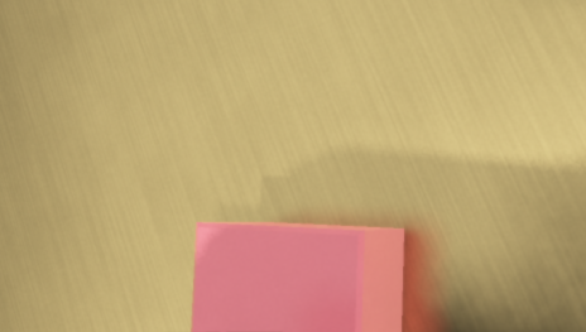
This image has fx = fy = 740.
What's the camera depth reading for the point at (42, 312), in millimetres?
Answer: 225 mm
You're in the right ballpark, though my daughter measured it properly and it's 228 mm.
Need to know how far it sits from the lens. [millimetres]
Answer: 228 mm
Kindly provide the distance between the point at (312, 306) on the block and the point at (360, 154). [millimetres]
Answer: 53 mm
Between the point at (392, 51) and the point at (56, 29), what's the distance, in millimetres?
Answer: 109 mm
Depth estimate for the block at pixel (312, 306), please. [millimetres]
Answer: 156 mm
